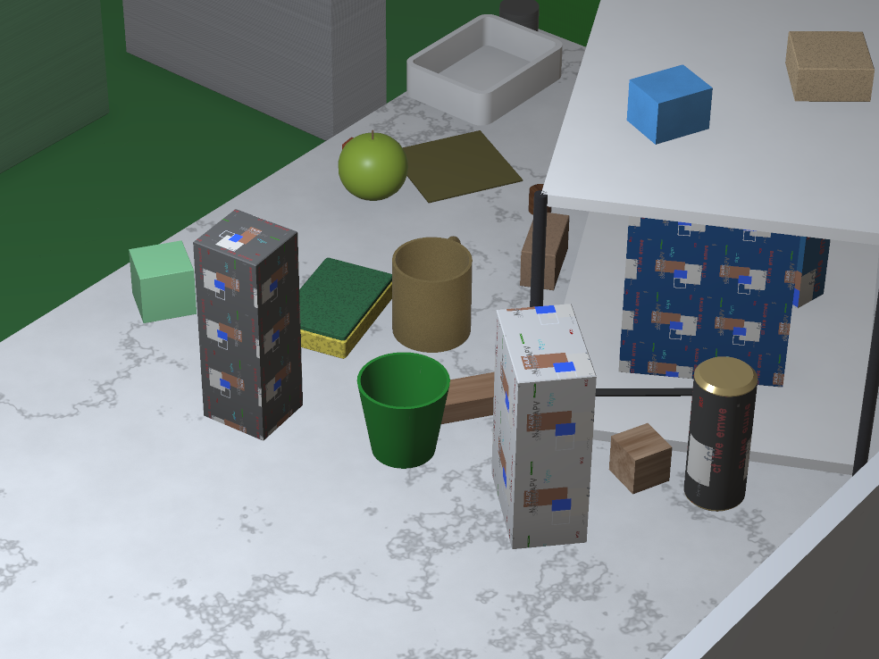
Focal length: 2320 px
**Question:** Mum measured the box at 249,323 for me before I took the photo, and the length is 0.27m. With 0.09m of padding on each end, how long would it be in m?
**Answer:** 0.45

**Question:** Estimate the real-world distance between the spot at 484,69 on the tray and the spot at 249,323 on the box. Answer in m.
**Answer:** 0.92

